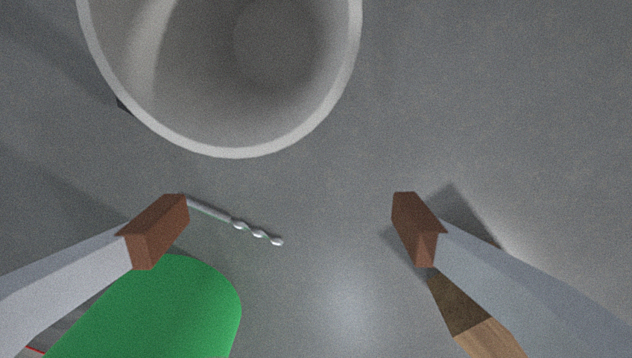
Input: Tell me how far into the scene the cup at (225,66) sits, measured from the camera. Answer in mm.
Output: 131
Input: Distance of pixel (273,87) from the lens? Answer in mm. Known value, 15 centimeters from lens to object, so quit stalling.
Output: 150
